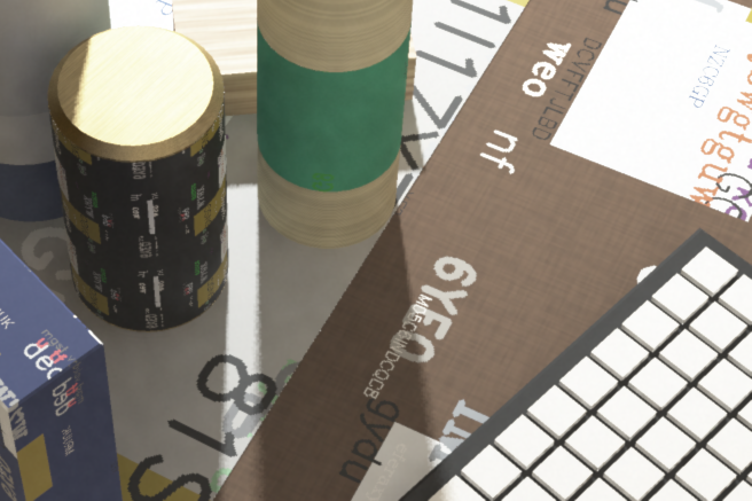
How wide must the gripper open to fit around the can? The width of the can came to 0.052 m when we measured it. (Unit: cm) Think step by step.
Physical size ≈ 5.2 cm (as stated)
So the width is 5.2 cm.
